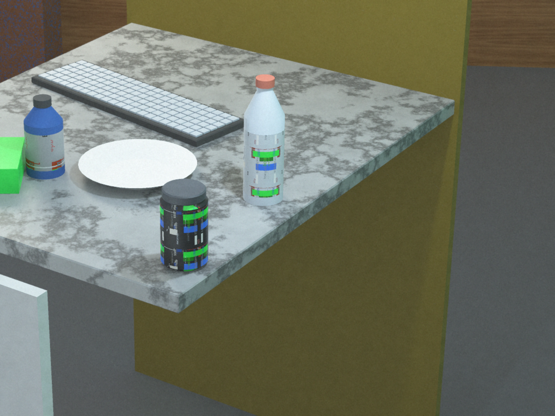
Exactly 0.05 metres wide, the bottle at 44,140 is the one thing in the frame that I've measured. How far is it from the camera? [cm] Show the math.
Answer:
True span ≈ 5.0 cm (given)
Edge pixels: (24, 137), (63, 135)
Apparent span = √((63 - 24)² + (137 - 135)²) = 39 px
Focal length ≈ 1580 px
Distance = focal length × true span / apparent span = 1580 × 5.0 / 39 = 202.6 cm
